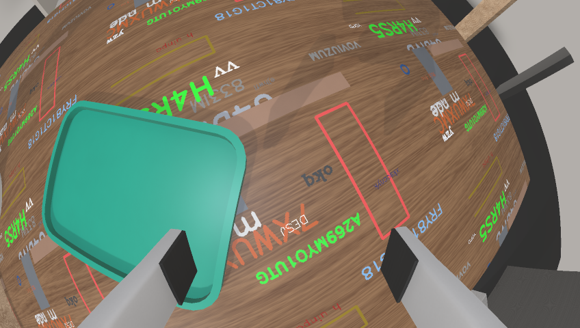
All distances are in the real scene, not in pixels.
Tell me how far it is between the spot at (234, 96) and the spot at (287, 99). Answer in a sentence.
As the crow flies, the spot at (234, 96) to the spot at (287, 99) is 46 millimeters.
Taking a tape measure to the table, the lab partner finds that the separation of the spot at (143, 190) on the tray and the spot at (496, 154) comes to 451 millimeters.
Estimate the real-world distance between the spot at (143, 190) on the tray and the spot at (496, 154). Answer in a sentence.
The vector from the spot at (143, 190) on the tray to the spot at (496, 154) has a length of 451 millimeters.
